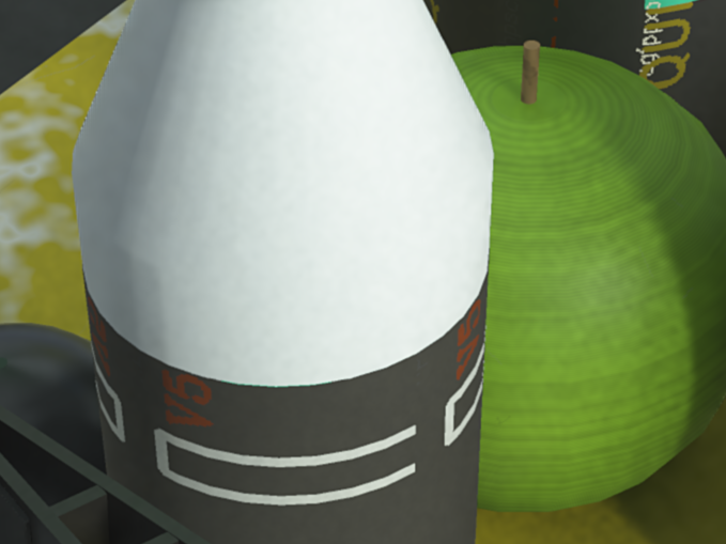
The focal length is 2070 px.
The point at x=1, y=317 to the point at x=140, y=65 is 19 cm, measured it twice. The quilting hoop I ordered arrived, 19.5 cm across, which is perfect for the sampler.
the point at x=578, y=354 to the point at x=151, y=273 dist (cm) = 10.3
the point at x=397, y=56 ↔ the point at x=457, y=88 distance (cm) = 1.7
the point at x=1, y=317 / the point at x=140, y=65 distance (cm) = 19
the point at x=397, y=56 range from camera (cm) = 26.9
